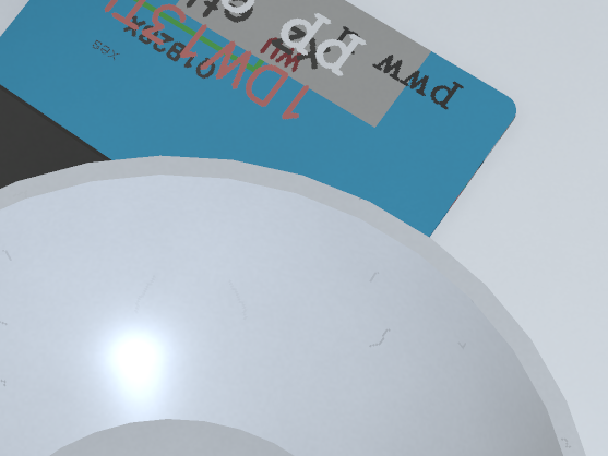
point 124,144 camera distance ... 609 millimeters
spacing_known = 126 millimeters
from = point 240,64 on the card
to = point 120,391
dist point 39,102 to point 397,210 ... 67 millimeters
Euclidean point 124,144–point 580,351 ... 89 millimeters
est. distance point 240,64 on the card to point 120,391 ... 126 millimeters
